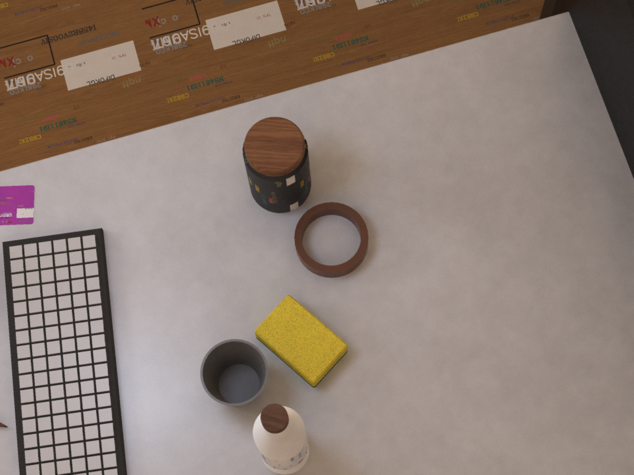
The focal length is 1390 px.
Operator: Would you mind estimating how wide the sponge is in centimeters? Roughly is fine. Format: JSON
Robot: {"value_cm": 7}
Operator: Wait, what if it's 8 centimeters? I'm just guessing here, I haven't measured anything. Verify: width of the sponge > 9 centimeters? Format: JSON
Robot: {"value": false}
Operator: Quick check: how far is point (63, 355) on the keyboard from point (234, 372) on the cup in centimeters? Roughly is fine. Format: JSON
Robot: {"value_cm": 22}
